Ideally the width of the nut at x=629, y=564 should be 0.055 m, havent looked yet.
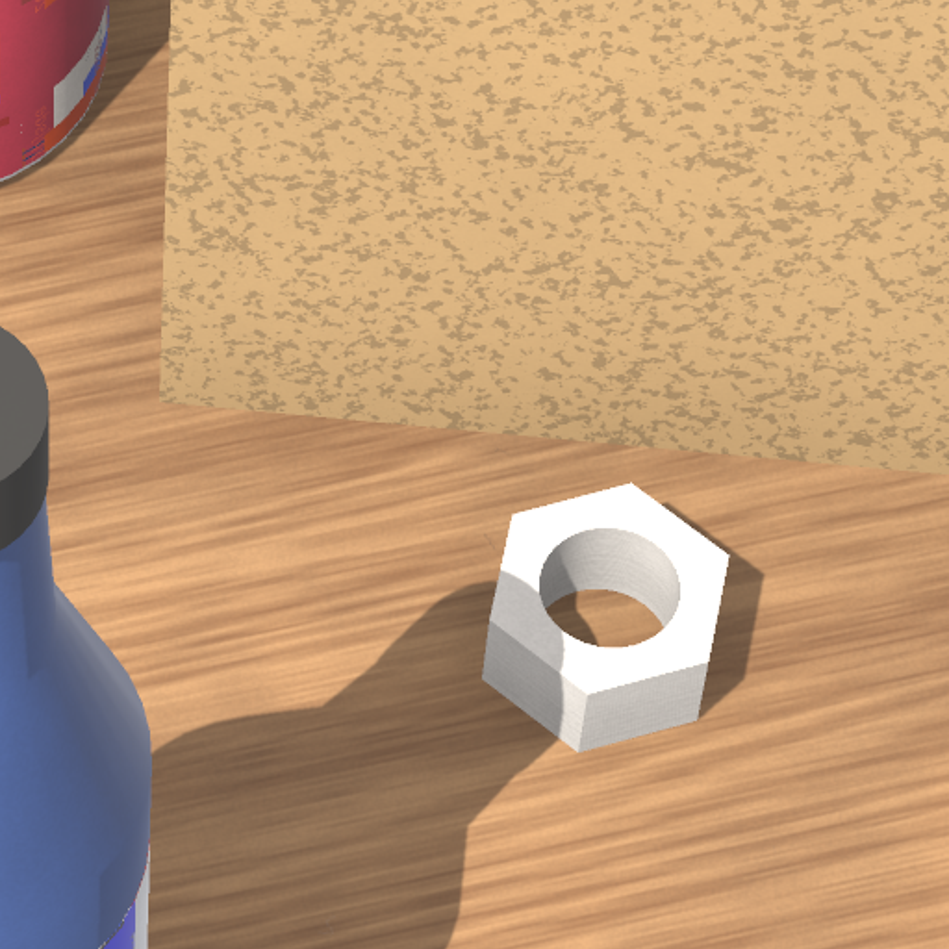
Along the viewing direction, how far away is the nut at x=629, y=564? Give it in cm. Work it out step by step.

Actual size ≈ 3.8 cm
Endpoints: (495, 596), (712, 639)
Apparent size = √((712 − 495)² + (639 − 596)²) = 221 px
Focal length ≈ 5550 px
Distance from the camera = focal length × actual size / apparent size = 5550 × 3.8 / 221 = 95.4 cm
